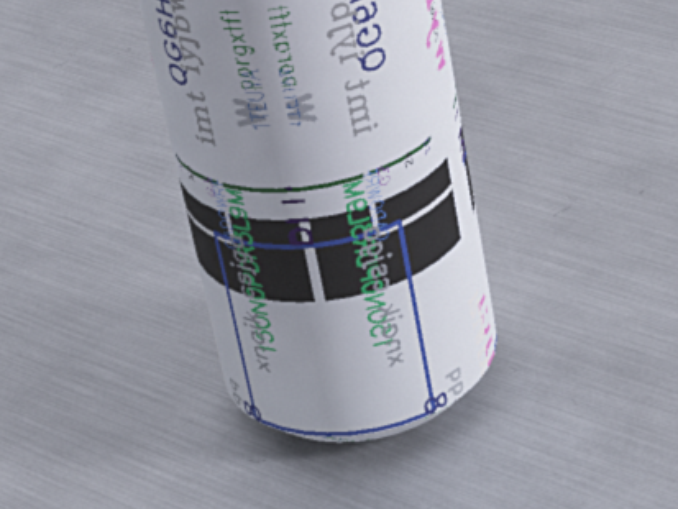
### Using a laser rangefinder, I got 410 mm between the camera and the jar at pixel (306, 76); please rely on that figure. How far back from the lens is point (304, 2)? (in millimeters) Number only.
404

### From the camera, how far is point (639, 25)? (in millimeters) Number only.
546

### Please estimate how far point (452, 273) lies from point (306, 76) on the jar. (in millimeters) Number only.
46

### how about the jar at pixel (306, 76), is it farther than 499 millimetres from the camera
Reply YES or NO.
NO

